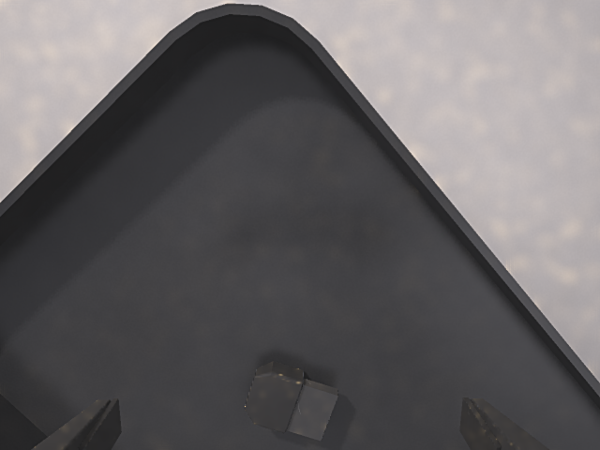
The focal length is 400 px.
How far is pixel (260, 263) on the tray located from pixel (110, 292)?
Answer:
They're about 69 millimeters apart.
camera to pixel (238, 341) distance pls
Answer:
Close to 182 millimeters.
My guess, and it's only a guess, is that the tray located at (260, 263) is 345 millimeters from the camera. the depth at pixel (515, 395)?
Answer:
It's roughly 184 millimeters from the lens.
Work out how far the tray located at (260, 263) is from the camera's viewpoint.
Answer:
The camera is 175 millimeters from the tray located at (260, 263).
